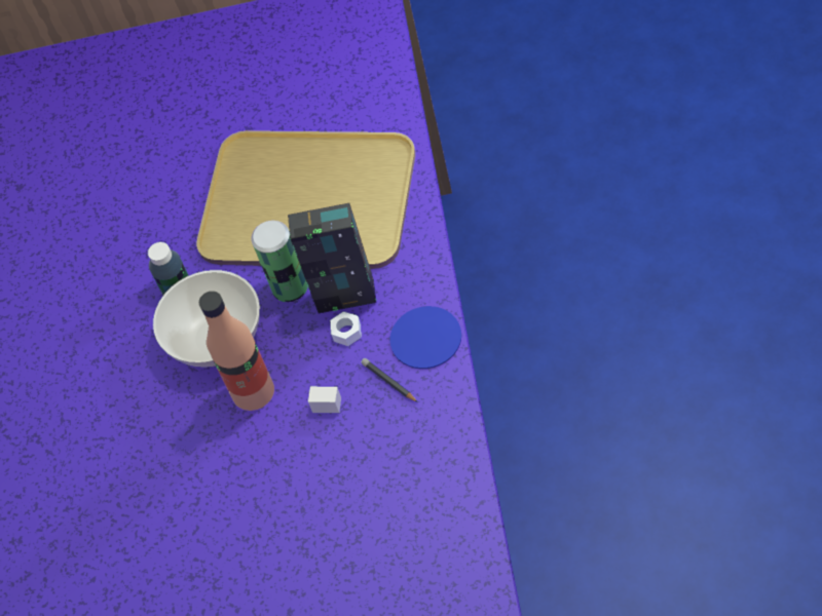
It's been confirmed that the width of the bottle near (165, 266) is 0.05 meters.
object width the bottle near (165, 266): 0.05 meters
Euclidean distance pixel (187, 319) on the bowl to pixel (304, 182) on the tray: 0.32 meters
